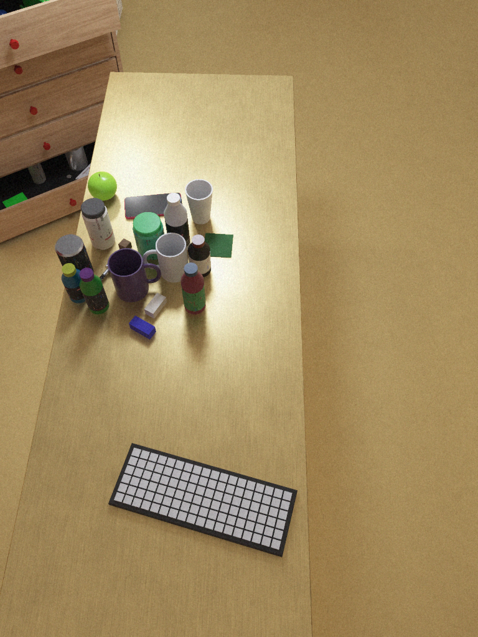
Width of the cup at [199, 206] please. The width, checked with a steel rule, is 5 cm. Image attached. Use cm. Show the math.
True size ≈ 5.0 cm, as given
Answer: 5.0 cm
